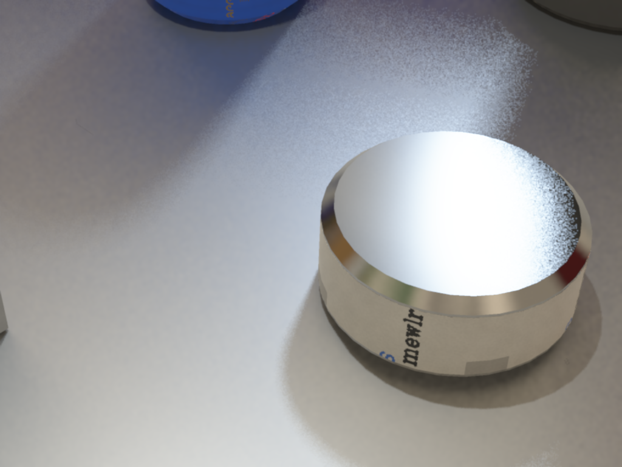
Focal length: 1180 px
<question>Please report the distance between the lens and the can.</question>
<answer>The depth is 352 mm.</answer>
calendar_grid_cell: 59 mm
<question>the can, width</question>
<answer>roughly 82 mm</answer>
